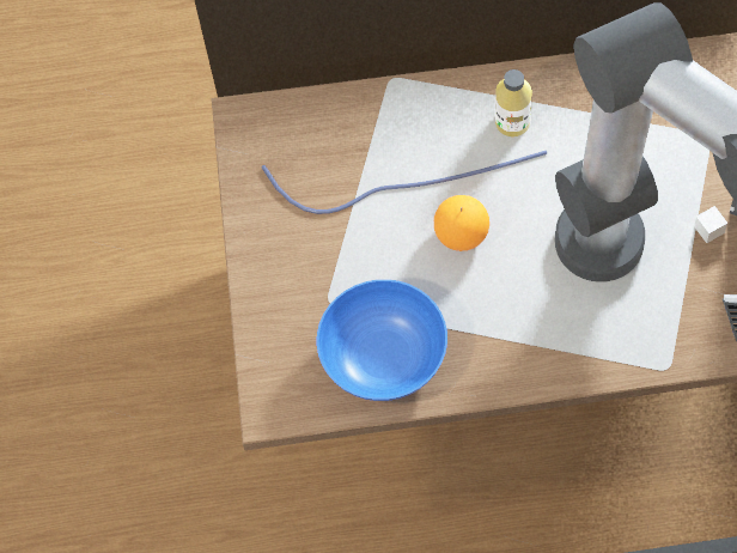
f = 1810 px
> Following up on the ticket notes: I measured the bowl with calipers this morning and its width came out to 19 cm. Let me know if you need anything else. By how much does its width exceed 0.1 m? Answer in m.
0.09 m
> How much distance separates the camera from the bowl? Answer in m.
2.71 m
